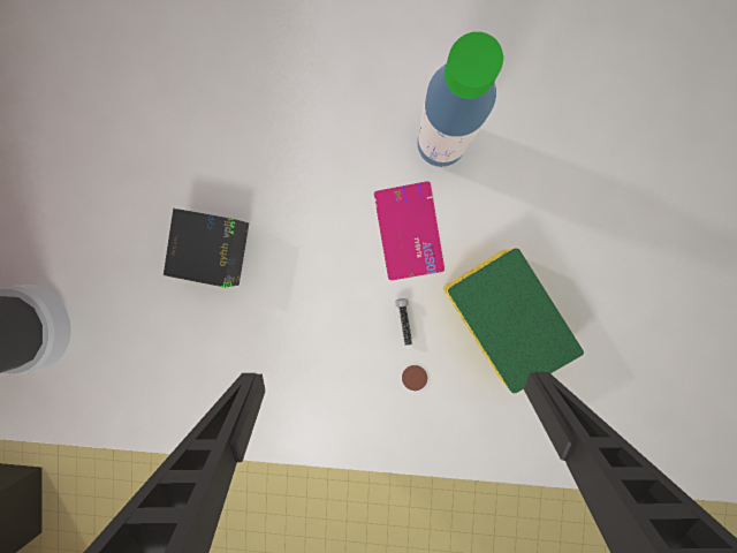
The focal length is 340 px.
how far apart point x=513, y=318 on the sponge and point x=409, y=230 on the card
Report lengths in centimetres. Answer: 11.9 centimeters
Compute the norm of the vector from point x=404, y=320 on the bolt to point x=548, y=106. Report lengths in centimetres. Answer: 23.4 centimeters
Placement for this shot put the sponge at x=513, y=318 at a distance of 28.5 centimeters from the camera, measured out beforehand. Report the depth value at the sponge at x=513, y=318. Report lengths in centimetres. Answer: 28.5 centimeters
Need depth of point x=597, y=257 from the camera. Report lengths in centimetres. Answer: 31 centimeters
